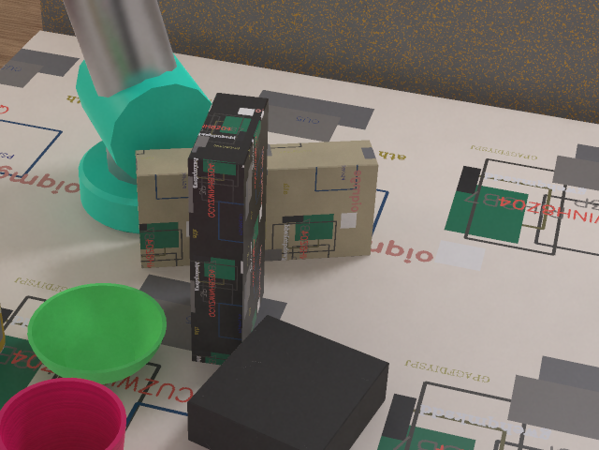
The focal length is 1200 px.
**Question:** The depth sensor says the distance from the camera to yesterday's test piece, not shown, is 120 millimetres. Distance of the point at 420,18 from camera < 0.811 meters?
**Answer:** No

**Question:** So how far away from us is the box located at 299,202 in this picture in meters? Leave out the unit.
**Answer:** 0.944

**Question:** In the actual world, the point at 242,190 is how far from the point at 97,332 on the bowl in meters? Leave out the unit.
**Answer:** 0.189

